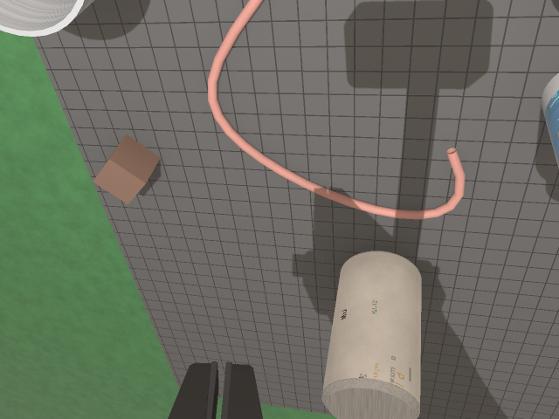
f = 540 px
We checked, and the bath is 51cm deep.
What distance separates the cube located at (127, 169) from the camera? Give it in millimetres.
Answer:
roughly 388 mm
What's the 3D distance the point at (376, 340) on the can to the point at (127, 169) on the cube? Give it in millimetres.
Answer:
roughly 213 mm
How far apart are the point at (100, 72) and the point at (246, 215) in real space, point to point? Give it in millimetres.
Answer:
roughly 156 mm
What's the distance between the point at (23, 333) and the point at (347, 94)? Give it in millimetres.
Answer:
roughly 2650 mm
